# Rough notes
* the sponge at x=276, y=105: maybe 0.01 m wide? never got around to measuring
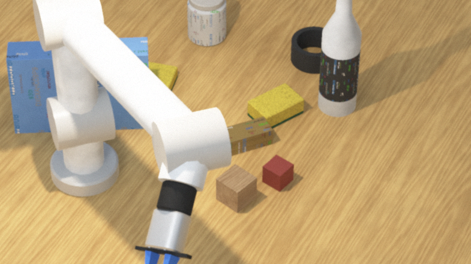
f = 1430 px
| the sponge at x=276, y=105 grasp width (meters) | 0.07 |
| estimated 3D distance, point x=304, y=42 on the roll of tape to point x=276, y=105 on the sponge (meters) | 0.23 |
